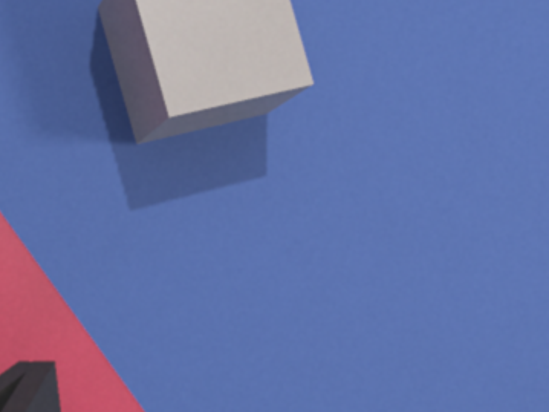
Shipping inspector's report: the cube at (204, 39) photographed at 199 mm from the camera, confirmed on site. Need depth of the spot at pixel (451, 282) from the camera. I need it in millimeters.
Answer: ~237 mm
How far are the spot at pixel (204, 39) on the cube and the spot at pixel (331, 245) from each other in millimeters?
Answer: ~52 mm
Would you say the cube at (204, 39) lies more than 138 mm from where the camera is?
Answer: Yes
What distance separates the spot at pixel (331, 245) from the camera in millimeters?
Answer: ~230 mm
